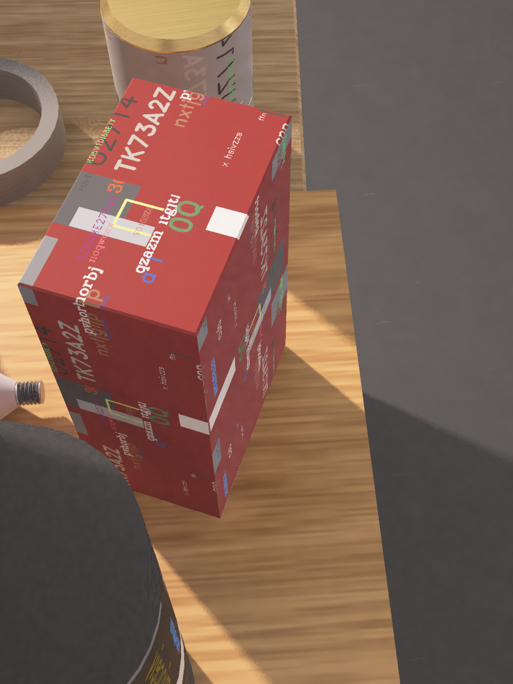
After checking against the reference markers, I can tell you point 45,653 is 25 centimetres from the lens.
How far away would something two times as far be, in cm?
50cm
